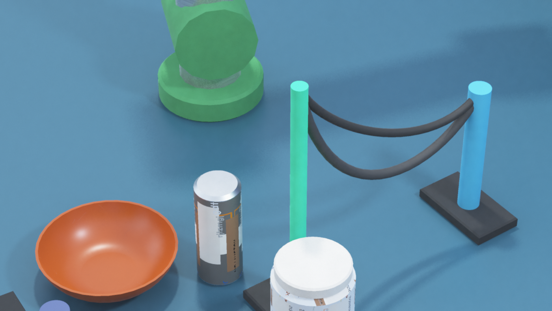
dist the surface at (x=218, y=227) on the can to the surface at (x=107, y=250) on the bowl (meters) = 0.17
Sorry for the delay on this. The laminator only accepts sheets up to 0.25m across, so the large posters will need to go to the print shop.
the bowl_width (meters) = 0.16
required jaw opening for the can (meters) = 0.05
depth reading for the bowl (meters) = 1.78
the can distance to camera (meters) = 1.68
